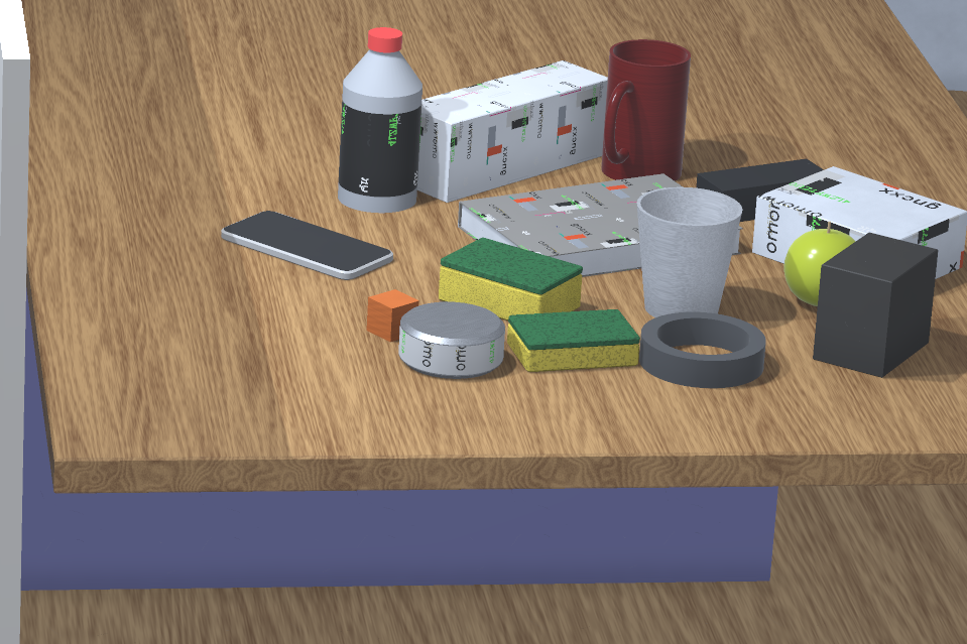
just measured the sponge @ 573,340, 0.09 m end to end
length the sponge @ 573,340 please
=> 0.09 m
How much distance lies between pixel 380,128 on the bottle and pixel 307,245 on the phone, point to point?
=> ~0.12 m
